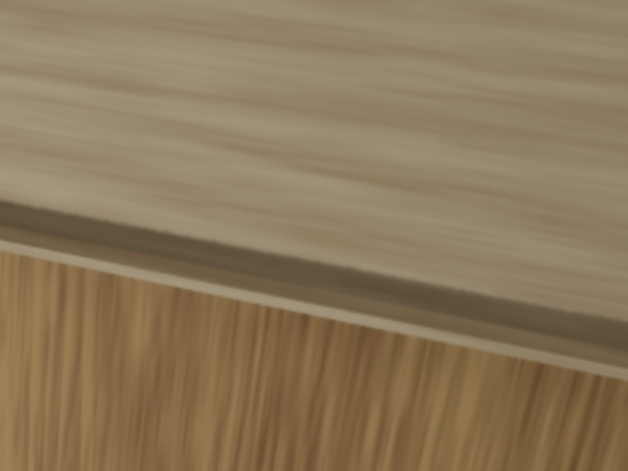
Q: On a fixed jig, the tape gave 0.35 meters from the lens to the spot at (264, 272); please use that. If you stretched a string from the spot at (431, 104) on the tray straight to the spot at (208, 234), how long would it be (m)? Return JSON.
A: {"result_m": 0.1}
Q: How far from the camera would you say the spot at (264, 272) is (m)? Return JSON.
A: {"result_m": 0.35}
